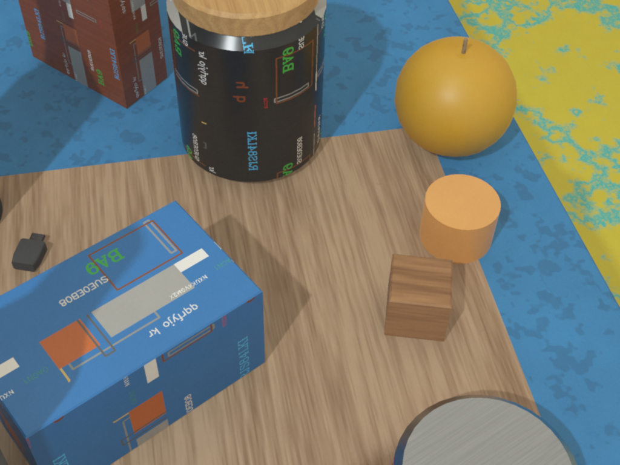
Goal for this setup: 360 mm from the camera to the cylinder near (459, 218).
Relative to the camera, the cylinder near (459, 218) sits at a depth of 518 mm.
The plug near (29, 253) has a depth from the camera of 524 mm.
